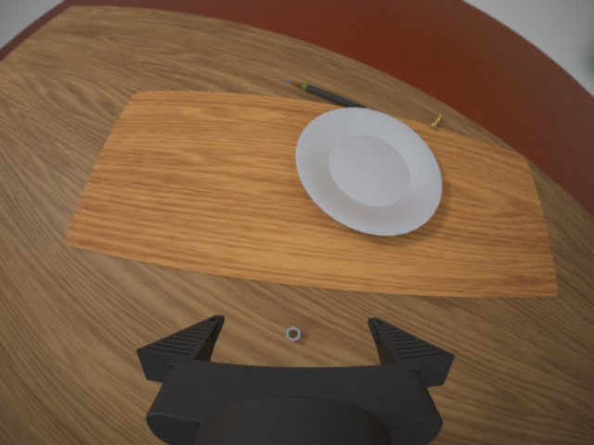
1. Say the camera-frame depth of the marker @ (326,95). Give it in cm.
I'd estimate 37.8cm.
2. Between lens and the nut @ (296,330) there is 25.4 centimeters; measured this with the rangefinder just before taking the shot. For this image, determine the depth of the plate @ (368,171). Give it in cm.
33.6cm from the camera.
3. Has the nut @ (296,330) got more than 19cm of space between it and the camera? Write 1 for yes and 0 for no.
1
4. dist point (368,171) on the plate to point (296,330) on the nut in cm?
20.3cm
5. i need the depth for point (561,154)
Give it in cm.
The camera is 151.9cm from point (561,154).
